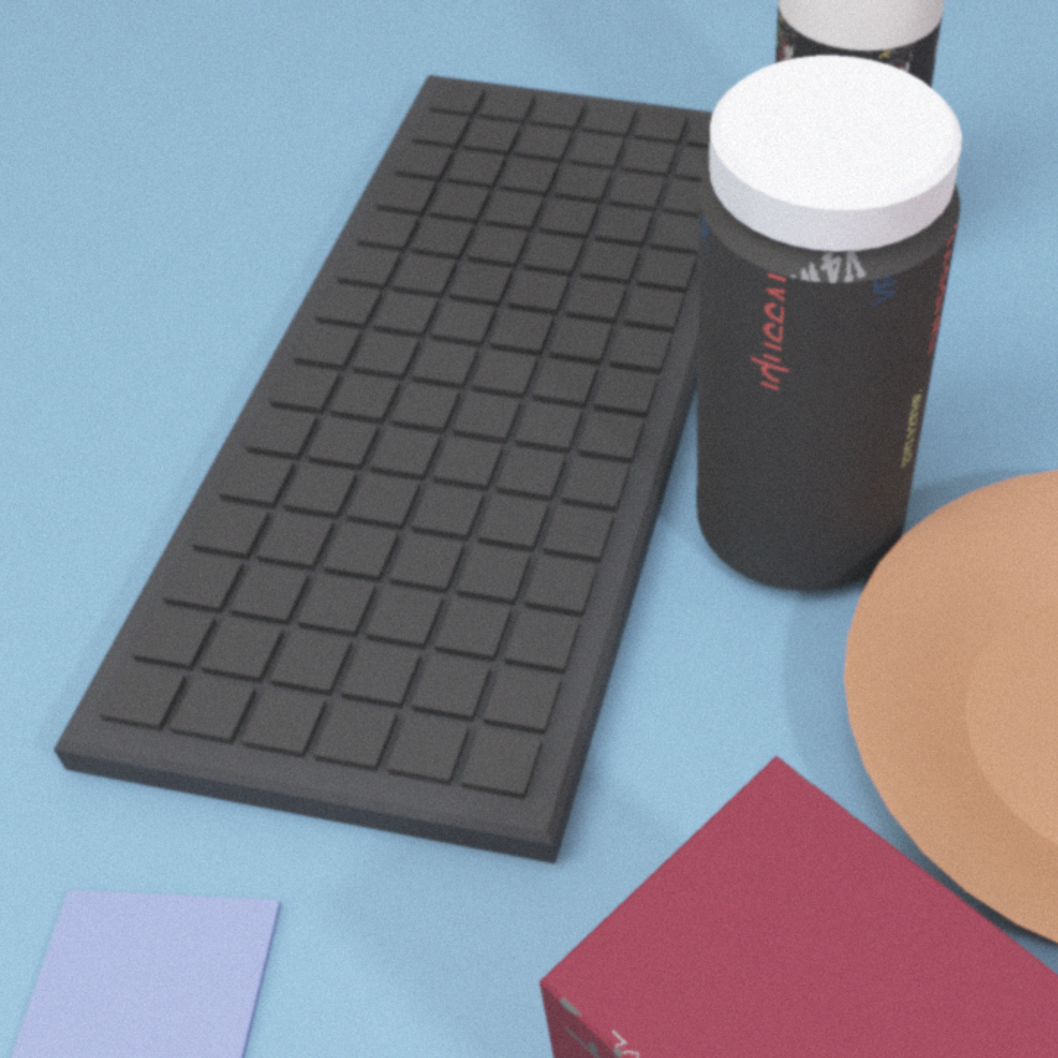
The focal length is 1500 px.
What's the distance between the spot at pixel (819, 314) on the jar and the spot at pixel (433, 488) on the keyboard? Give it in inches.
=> 5.5
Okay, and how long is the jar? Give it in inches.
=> 5.6
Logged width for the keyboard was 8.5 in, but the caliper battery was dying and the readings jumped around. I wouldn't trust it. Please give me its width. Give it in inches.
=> 5.2
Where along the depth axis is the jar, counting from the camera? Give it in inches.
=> 13.4
